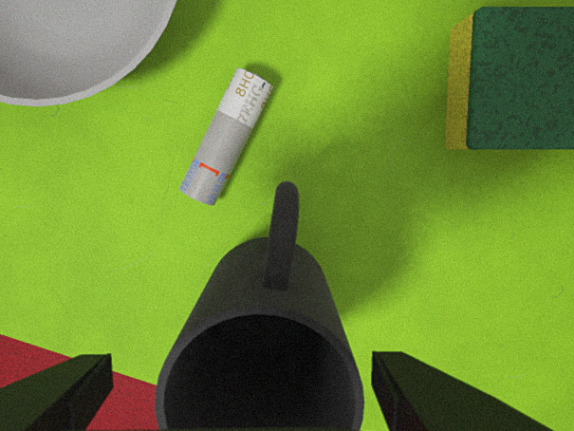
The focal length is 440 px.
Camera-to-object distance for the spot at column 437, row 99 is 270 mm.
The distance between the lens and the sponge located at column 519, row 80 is 231 mm.
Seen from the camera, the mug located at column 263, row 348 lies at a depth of 287 mm.
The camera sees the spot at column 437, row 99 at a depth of 270 mm.
